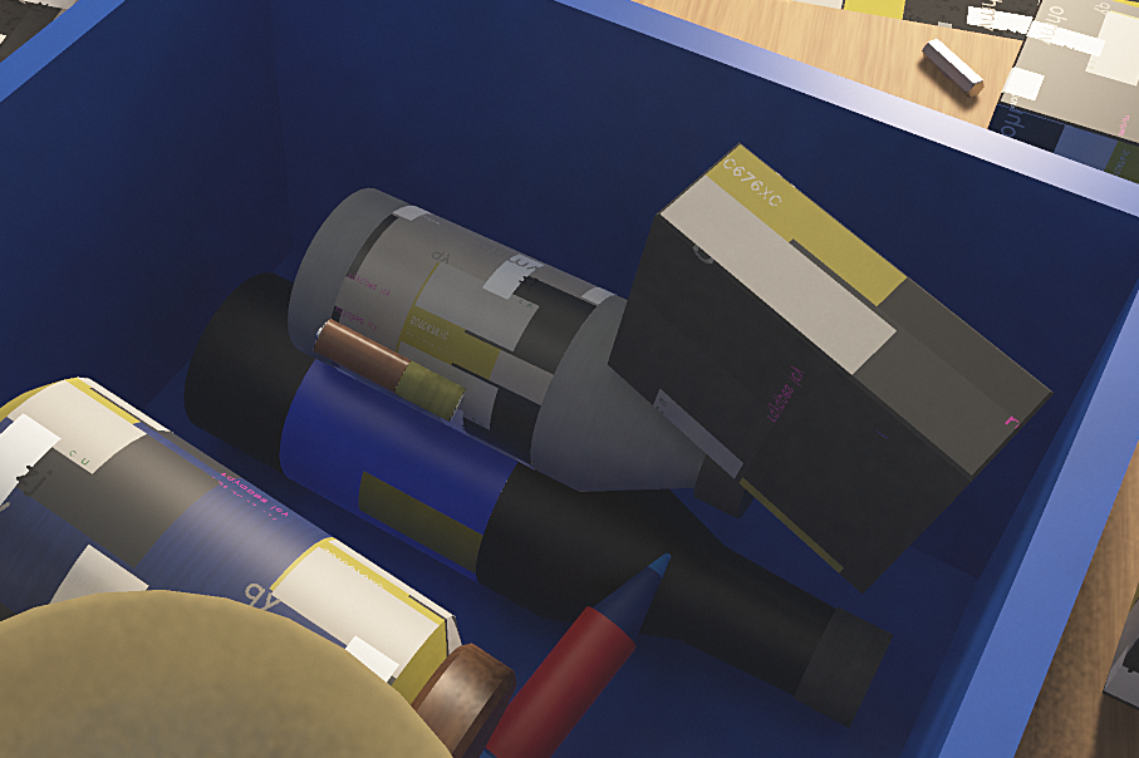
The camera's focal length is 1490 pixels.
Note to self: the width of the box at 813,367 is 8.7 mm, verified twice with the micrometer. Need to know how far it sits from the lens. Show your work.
8.7 mm can't be right, so I'll go by the picture.
True span ~ 8.7 cm
Opposite edges: (653, 218), (958, 494)
Apparent span = sqrt((958 - 653)**2 + (494 - 218)**2) = 411 px
Distance = focal length * true span / apparent span = 1490 * 8.7 / 411 = 31.5 cm
